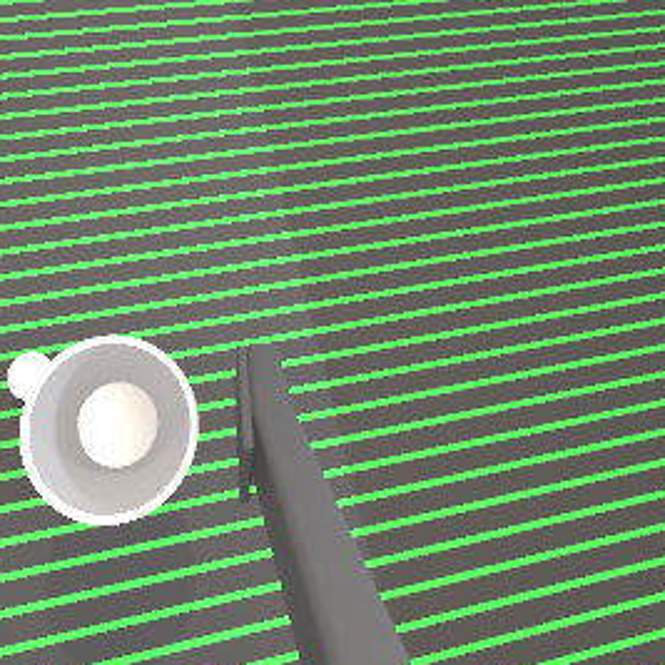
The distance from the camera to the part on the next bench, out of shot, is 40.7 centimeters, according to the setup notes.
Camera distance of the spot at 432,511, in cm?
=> Roughly 34.2 centimeters
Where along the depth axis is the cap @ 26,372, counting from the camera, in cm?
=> Roughly 26.7 centimeters
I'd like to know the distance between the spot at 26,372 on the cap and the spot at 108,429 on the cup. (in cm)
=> Roughly 5.1 centimeters
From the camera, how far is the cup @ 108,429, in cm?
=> Roughly 29 centimeters
